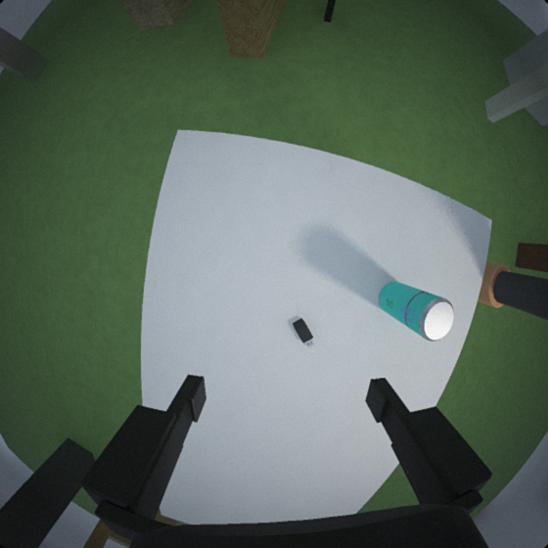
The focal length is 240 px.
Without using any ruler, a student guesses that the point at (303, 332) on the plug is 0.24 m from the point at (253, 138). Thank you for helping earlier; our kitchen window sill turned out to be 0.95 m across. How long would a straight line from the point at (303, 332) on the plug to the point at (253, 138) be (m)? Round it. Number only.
0.31
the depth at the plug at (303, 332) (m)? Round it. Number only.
0.36
